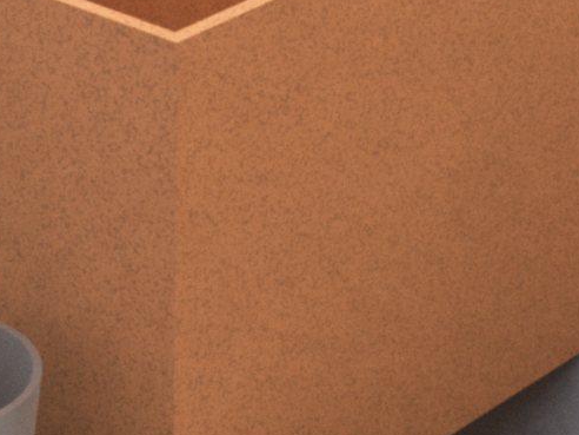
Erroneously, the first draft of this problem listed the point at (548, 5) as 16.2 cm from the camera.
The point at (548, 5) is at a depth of 116.4 cm.
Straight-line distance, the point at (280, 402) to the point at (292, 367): 1.3 cm.
